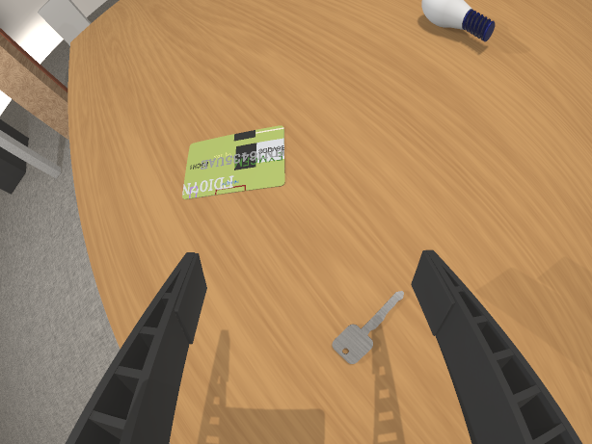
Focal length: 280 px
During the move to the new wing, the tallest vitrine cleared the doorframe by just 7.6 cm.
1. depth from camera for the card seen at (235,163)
21.5 cm
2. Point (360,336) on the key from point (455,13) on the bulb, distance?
29 cm
